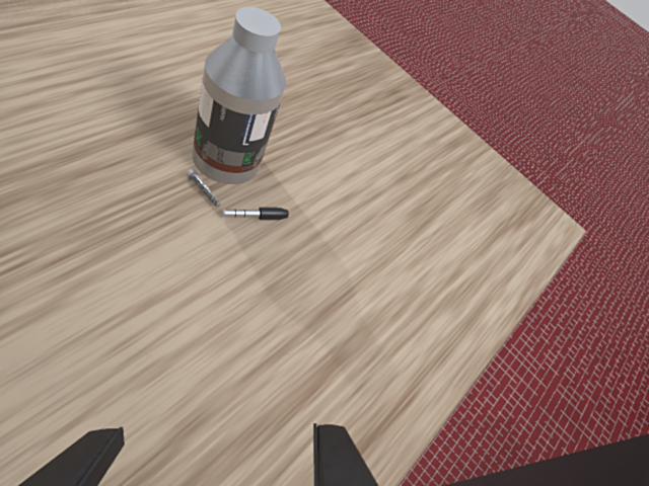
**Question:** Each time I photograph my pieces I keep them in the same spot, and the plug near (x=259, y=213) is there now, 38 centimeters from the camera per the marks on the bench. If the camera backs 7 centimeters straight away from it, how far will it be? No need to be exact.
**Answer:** 45 centimeters

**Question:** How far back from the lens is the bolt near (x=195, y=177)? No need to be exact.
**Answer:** 38 centimeters

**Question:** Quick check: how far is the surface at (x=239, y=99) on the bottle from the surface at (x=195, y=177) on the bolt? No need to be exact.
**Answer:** 9 centimeters

